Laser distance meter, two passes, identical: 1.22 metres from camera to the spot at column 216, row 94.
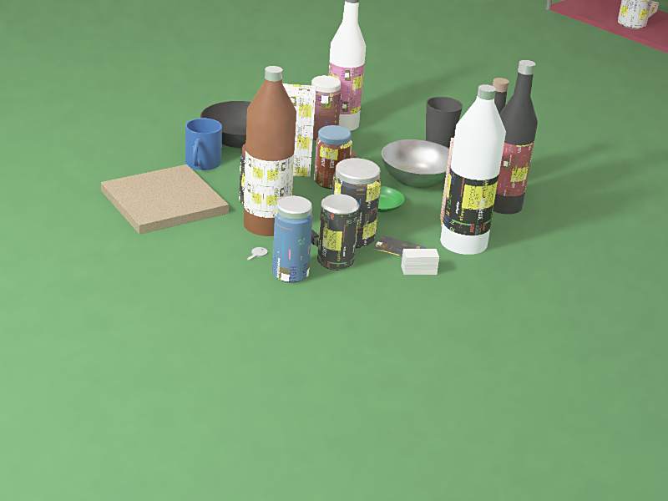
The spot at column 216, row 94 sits 1.22 metres from the camera.
